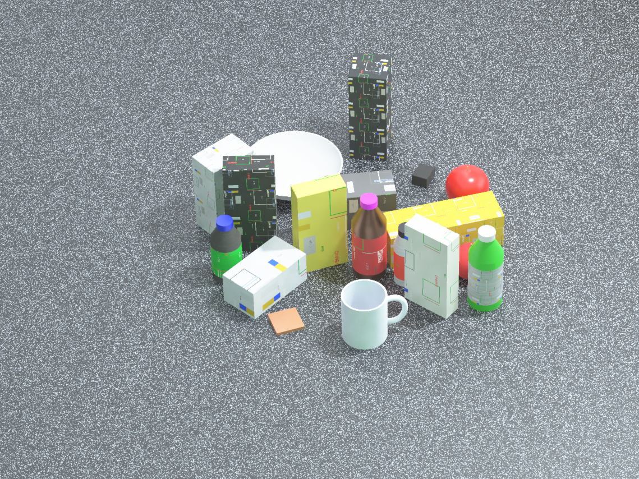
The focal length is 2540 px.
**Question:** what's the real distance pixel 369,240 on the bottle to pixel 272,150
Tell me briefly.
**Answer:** About 1.3 feet apart.

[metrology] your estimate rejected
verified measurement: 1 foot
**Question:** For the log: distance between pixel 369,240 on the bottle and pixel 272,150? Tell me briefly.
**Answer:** Straight line: 1 foot.

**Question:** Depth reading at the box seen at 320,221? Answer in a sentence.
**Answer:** The camera is 11.5 feet from the box seen at 320,221.

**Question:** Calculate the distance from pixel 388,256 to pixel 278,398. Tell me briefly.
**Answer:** Straight line: 1 foot.

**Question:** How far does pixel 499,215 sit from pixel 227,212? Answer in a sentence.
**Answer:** I get 1.2 feet.

